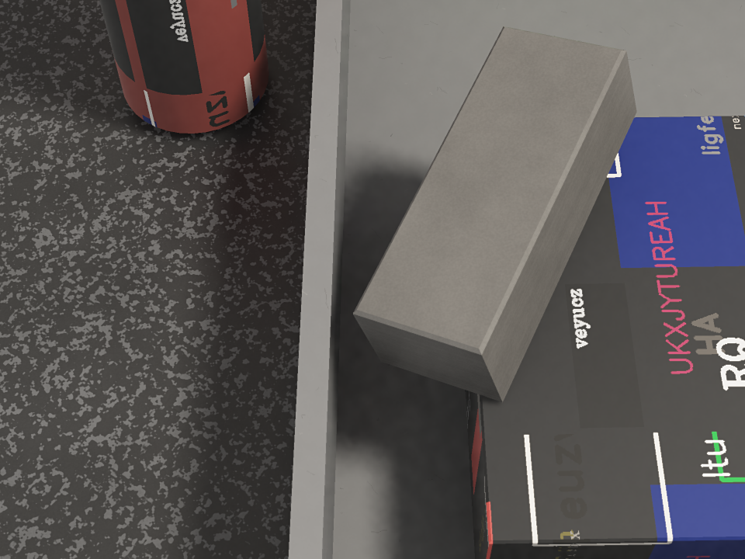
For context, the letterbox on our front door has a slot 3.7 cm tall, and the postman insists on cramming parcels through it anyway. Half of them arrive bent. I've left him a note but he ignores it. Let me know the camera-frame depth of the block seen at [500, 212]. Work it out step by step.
Real span: about 5.7 cm
Opposite edges: (428, 171), (576, 239)
Apparent span = sqrt((576 - 428)^2 + (239 - 171)^2) = 163 px
Focal length: about 1310 px
Distance from the camera = focal length * real span / apparent span = 1310 * 5.7 / 163 = 45.8 cm
